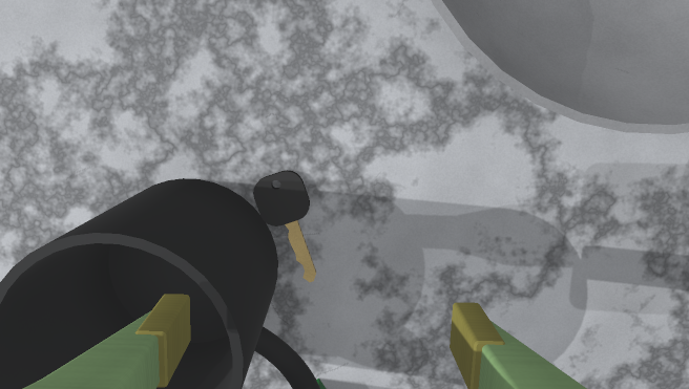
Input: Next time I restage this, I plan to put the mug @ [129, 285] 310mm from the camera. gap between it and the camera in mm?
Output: Around 250mm.
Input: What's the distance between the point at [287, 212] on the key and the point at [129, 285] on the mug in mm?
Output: Just about 77mm.
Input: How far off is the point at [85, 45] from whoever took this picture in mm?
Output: 234mm from the camera.
